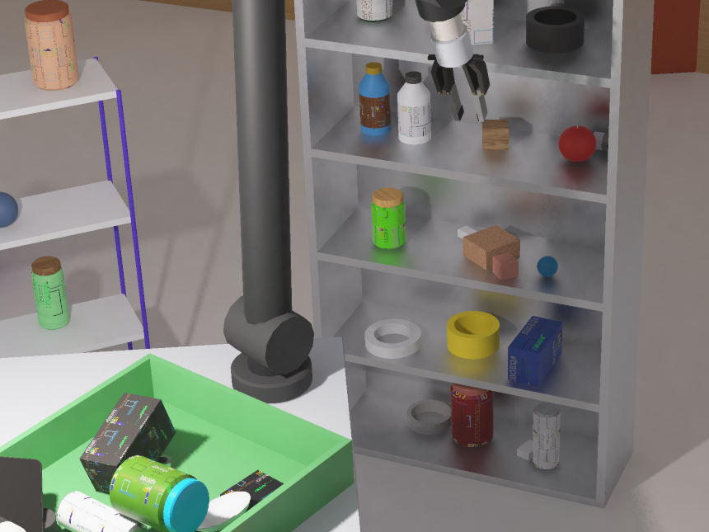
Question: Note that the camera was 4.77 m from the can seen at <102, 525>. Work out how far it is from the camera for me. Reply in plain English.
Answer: The depth of the can seen at <102, 525> is 4.77 m.

